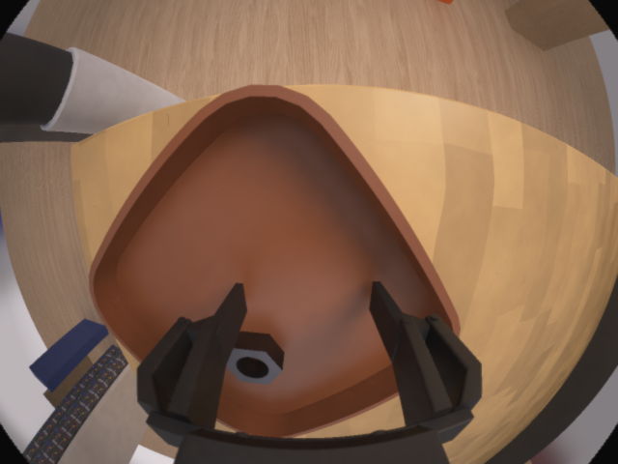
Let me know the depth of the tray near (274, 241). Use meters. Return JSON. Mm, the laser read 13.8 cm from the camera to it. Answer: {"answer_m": 0.138}
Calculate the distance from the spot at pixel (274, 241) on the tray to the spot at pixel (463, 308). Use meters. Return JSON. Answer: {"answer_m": 0.17}
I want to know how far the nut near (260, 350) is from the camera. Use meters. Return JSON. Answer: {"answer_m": 0.137}
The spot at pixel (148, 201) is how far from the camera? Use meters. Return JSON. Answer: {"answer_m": 0.115}
